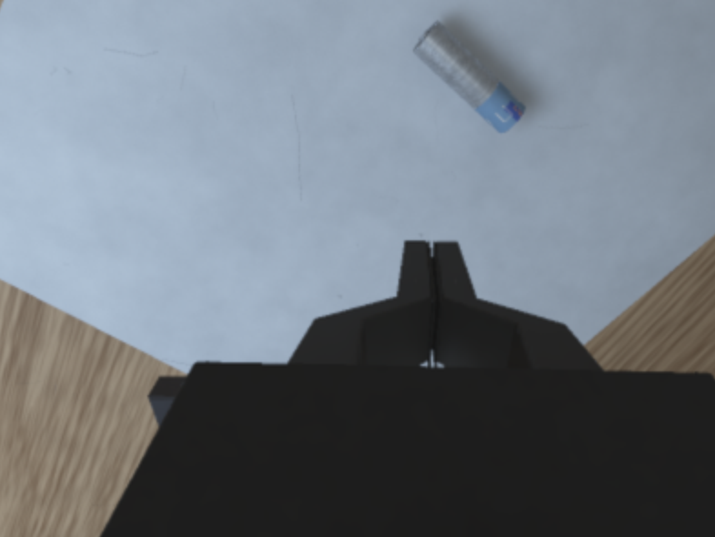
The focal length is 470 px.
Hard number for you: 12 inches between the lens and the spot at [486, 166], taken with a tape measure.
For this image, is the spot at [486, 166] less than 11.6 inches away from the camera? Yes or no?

No

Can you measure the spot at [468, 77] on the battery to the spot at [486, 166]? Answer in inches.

Around 2.6 inches

